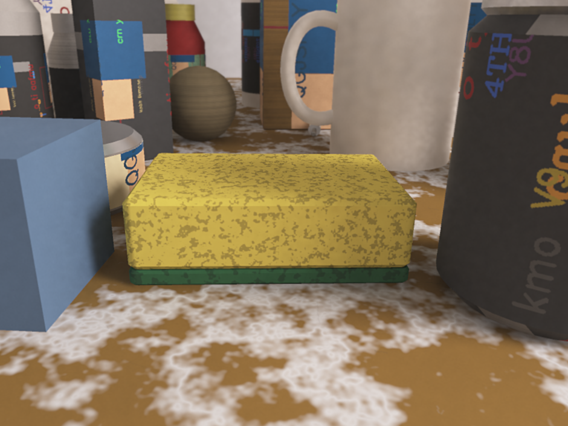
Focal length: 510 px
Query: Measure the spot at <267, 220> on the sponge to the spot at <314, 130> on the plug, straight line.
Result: roughly 0.249 m
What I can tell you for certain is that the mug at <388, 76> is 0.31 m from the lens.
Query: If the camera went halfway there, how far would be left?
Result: 0.155 m
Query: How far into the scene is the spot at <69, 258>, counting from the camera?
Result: roughly 0.168 m
